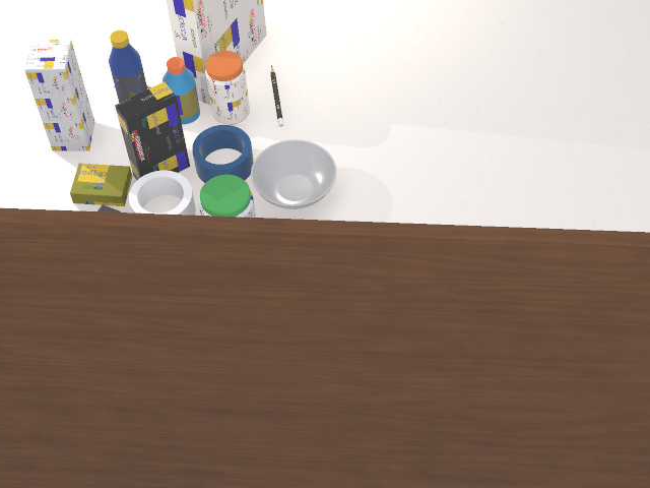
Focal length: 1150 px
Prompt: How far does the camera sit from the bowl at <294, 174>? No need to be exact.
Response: Approximately 2 m.

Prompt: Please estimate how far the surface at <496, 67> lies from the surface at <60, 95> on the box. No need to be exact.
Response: They're about 0.8 m apart.

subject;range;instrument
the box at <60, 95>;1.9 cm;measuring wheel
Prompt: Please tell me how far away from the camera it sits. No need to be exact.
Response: That 1.9 cm doesn't fit this picture. I'd estimate 1.9 m.

